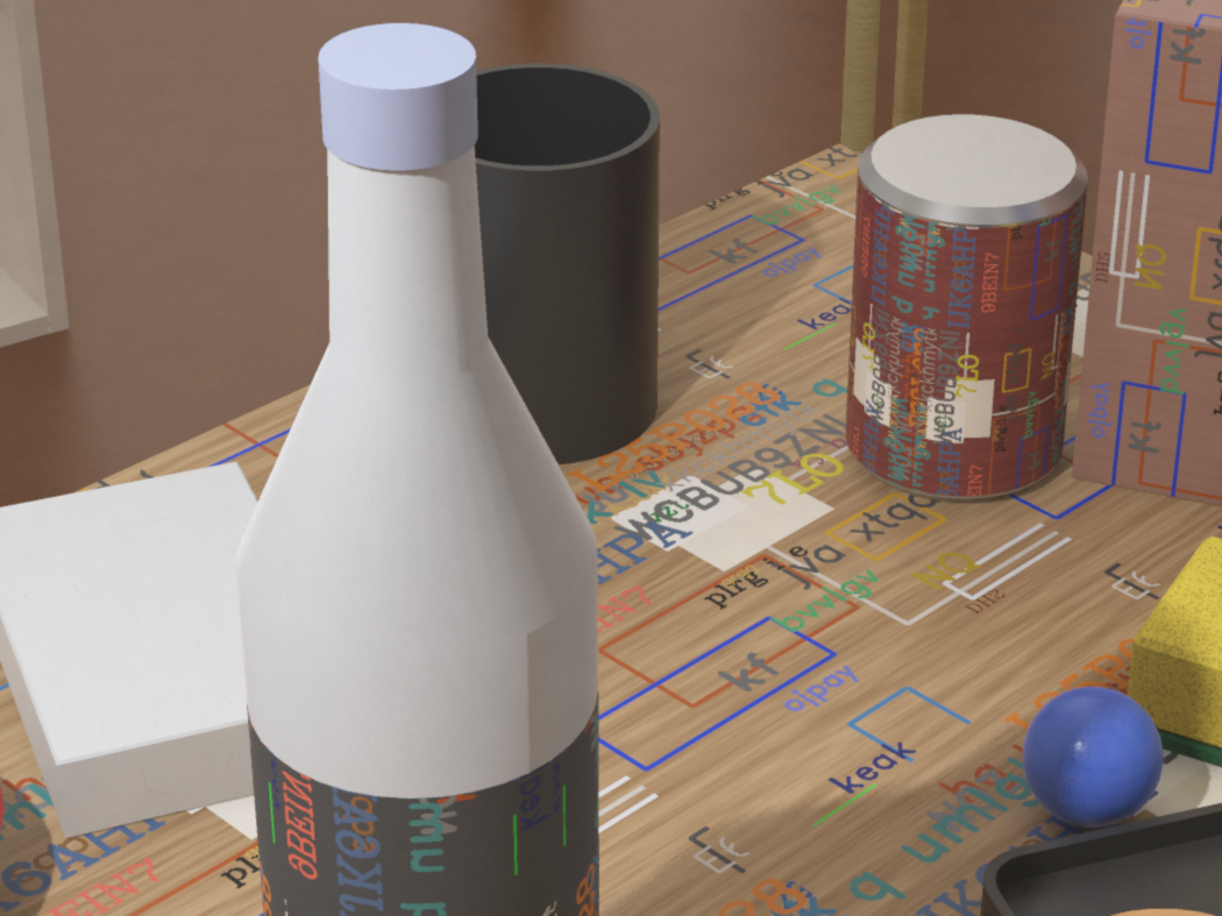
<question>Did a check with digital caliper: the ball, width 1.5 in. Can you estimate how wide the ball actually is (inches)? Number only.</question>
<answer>1.5</answer>
